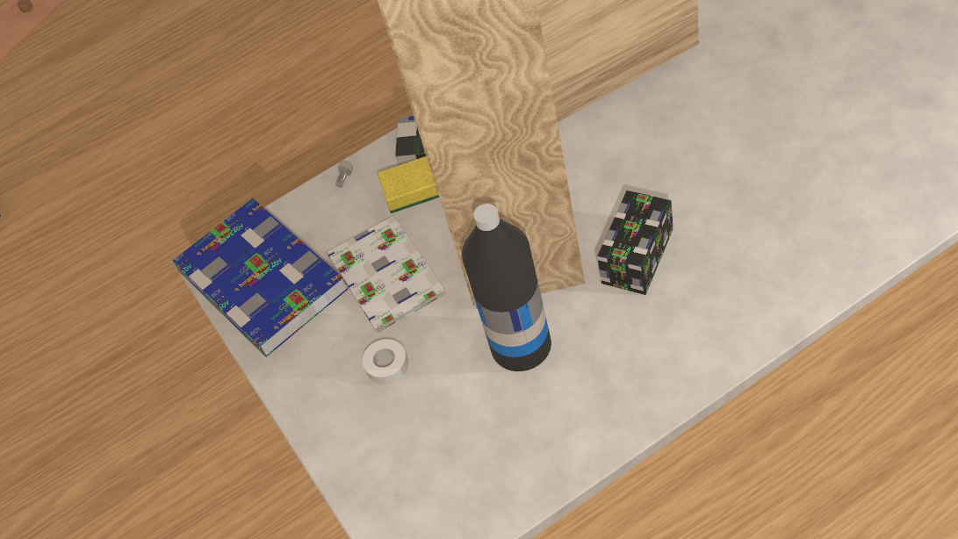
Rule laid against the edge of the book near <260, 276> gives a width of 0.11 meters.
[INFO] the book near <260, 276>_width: 0.11 meters
